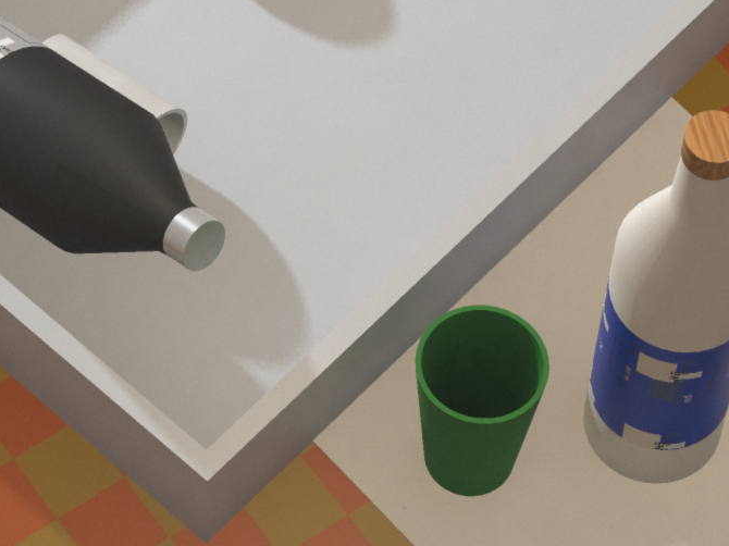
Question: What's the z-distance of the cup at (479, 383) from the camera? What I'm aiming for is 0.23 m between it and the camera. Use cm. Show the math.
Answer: True size ≈ 6.3 cm
Opposite edges: (419, 400), (539, 400)
Size in the image = 539 - 419 = 120 px
Focal length ≈ 4060 px
Distance = focal length × true size / size in the image = 4060 × 6.3 / 120 = 213.2 cm
